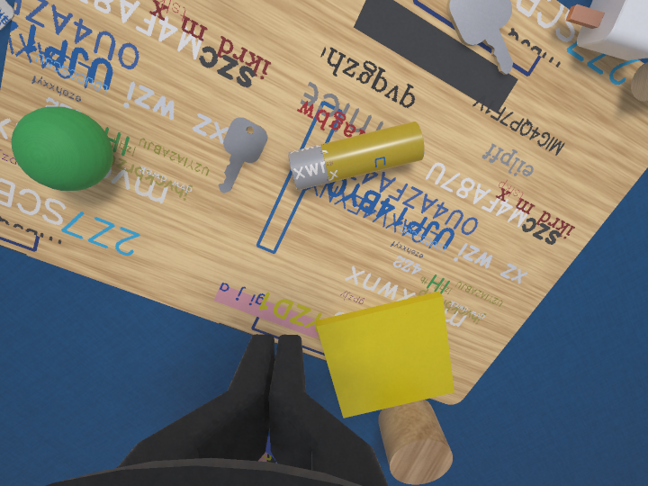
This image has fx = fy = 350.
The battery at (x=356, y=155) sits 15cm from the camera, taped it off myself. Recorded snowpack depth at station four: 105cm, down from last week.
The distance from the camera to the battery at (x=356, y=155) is 15cm.
